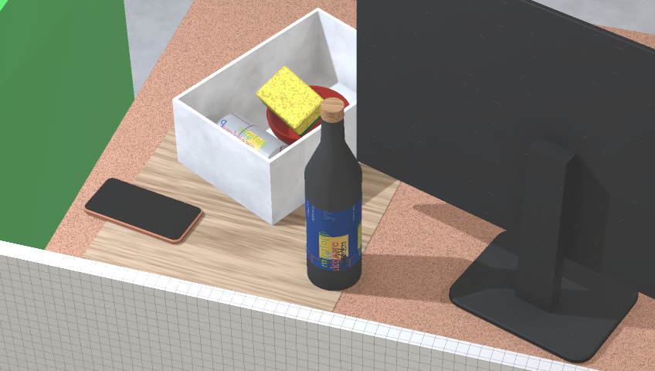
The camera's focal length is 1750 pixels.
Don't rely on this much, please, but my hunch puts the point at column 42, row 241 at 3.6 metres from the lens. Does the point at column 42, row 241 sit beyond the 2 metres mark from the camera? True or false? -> true
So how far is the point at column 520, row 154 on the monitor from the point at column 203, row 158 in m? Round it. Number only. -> 0.5
